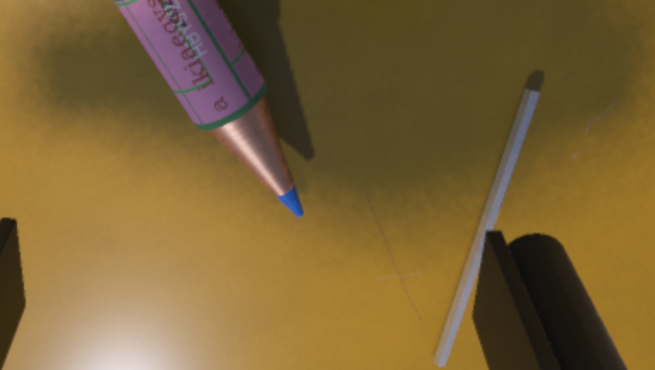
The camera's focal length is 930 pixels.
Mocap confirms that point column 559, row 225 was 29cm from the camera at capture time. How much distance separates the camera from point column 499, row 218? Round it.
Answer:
approximately 29cm
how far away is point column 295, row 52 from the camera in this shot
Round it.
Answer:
approximately 26cm
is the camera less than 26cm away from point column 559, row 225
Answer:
no
